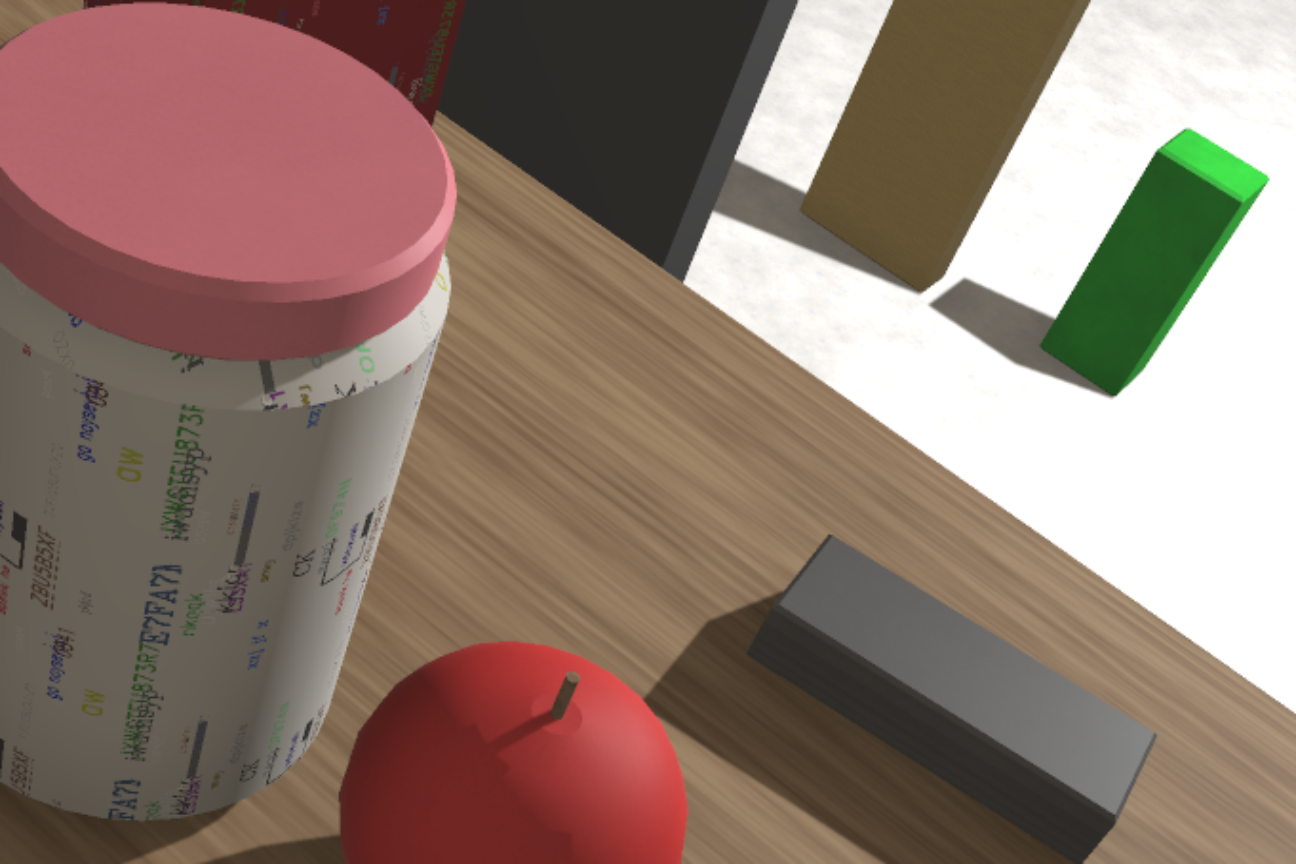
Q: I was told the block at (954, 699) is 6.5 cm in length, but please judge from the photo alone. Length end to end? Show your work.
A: Distance: about 41.3 cm
Endpoints: (786, 590), (1124, 804)
Apparent size = sqrt((1124 - 786)^2 + (804 - 590)^2) = 400 px
Focal length: about 1850 px
True size = distance * apparent size / focal length = 41.3 * 400 / 1850 = 8.9 cm
